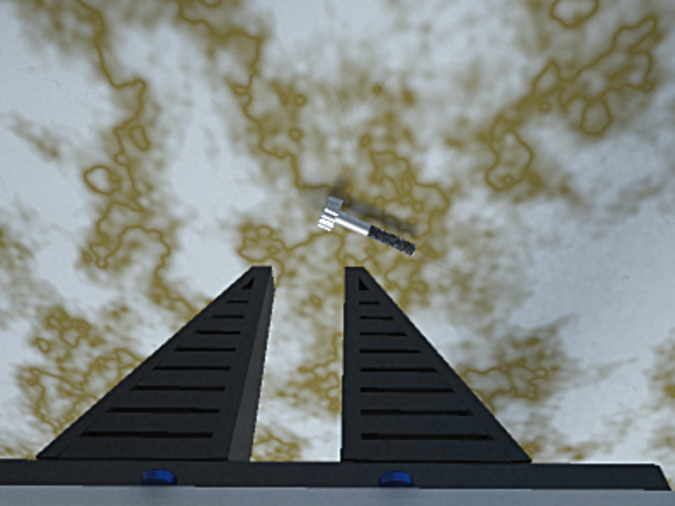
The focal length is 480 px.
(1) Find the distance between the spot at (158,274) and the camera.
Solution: 243 millimetres
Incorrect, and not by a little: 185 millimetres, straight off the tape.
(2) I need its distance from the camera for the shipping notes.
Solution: 185 millimetres
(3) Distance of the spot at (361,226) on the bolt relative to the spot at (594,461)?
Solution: 150 millimetres
